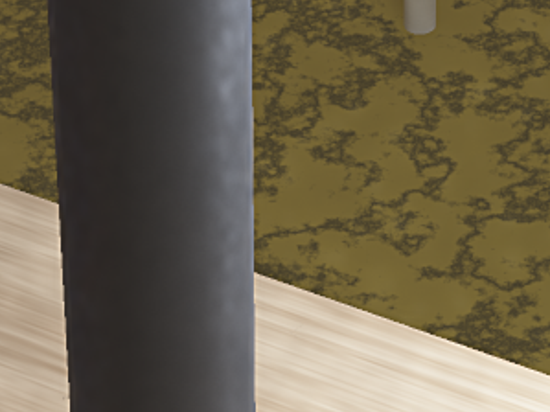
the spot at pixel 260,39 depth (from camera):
2.614 m
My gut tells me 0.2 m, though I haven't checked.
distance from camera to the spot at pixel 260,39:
2.614 m
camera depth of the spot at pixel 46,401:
1.311 m
